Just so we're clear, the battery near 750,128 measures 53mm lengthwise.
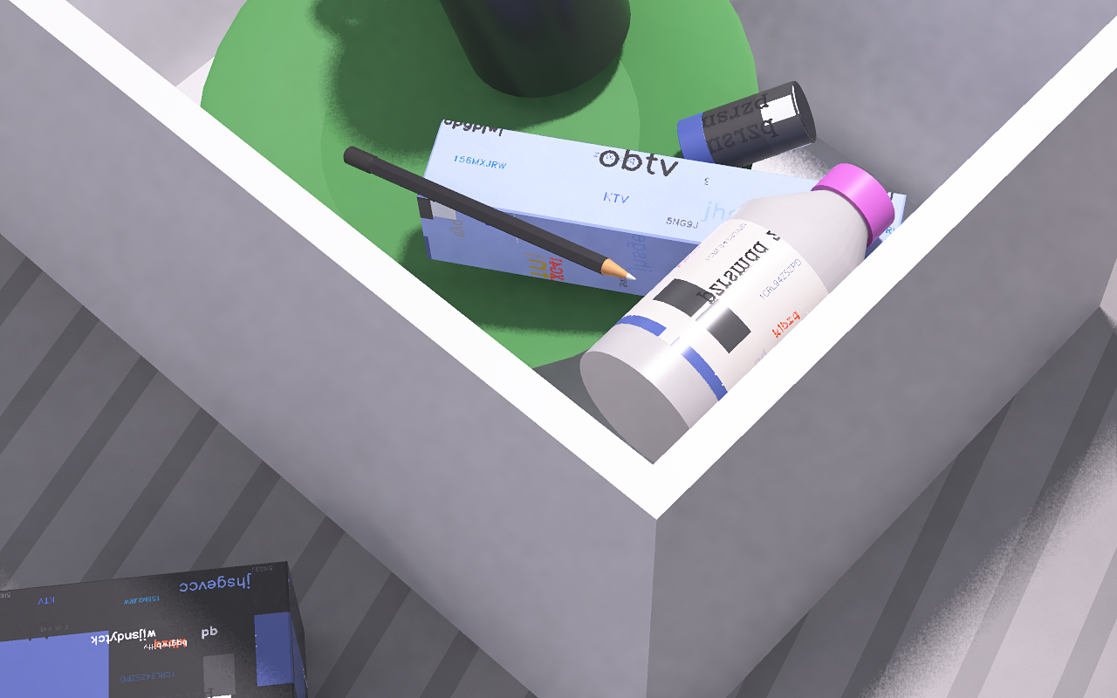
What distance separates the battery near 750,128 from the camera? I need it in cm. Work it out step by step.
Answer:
Physical span = 5.3 cm (as stated)
Edges: (682, 152), (810, 109)
Apparent span = √((810 − 682)² + (152 − 109)²) = 135 px
Focal length ≈ 2260 px
Distance = focal length × physical span / apparent span = 2260 × 5.3 / 135 = 88.7 cm
